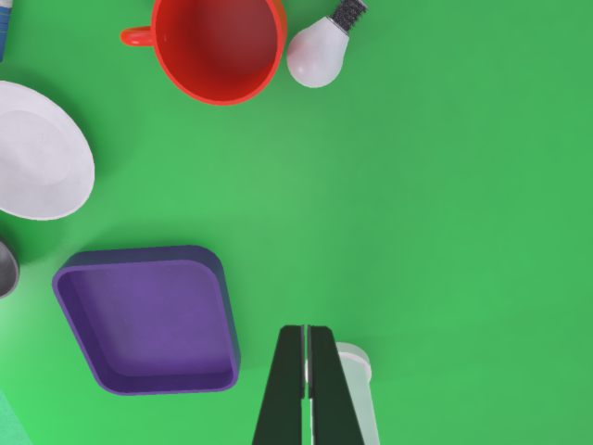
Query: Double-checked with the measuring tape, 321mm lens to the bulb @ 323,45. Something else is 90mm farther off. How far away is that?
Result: 411mm
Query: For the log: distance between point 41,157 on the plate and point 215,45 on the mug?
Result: 216mm
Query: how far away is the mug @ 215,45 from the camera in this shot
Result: 359mm
